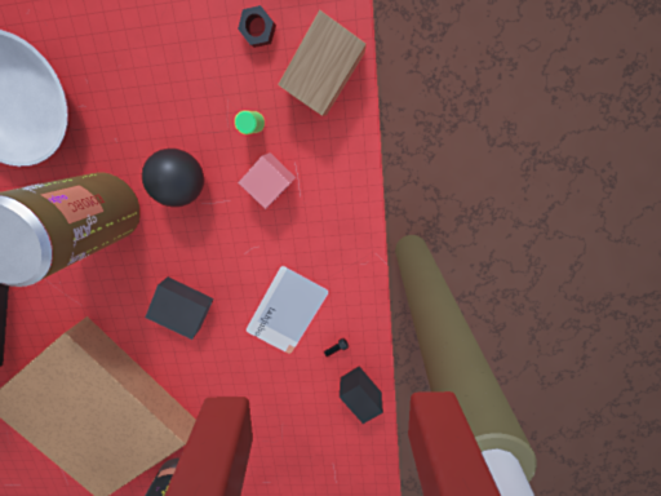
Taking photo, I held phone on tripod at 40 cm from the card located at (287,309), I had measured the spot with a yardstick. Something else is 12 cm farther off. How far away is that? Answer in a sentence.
That would be 52 cm.
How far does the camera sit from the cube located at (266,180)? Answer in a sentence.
The distance between the lens and the cube located at (266,180) is 32.8 cm.
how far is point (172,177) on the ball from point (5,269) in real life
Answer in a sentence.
The direct distance between point (172,177) on the ball and point (5,269) works out to 12.9 cm.
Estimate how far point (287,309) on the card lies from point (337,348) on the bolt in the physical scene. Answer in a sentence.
Between point (337,348) on the bolt and point (287,309) on the card, the distance is 6.6 cm.
